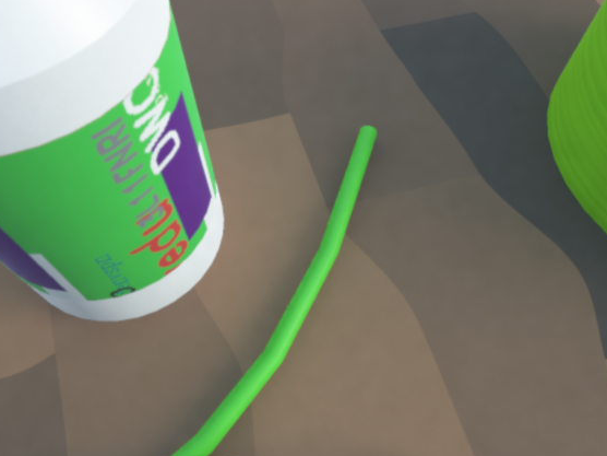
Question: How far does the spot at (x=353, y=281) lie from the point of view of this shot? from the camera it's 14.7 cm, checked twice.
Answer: According to the information above, 14.7 cm.

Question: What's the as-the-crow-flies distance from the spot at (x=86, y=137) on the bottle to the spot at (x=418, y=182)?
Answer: 10.8 cm

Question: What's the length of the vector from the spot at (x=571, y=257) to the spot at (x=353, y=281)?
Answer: Straight line: 6.6 cm.

